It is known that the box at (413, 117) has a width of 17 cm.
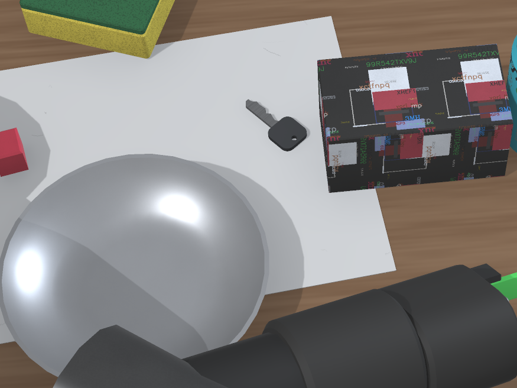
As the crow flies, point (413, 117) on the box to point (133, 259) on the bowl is 28.4 cm.
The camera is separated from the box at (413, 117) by 124.8 cm.
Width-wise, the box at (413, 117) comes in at 17 cm.
